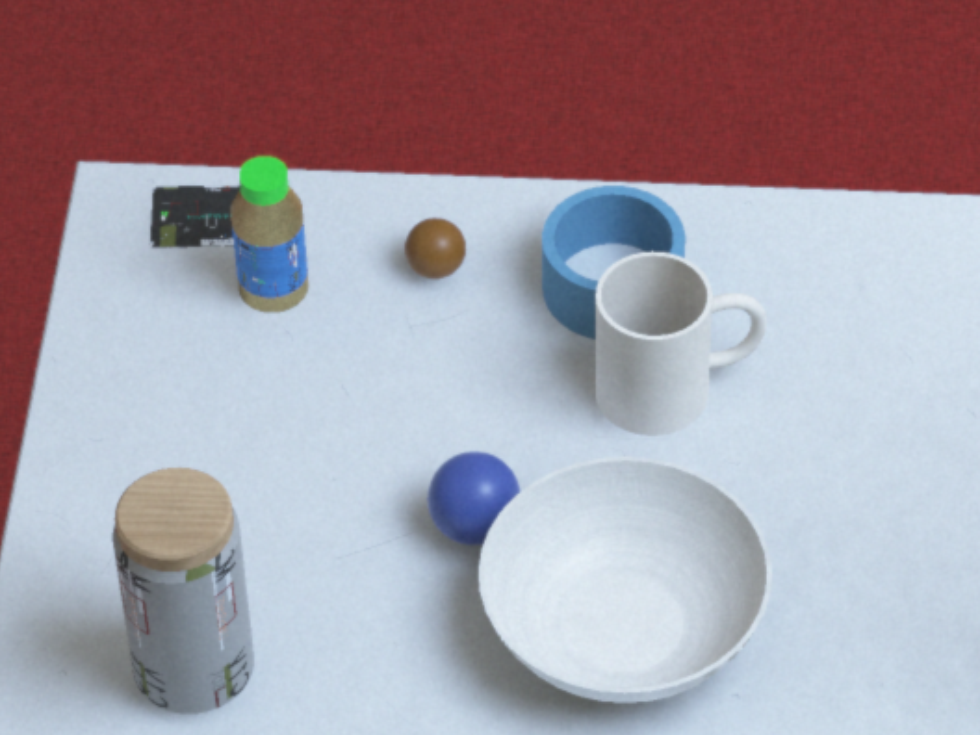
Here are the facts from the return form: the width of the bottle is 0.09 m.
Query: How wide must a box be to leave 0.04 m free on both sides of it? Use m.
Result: 0.17 m
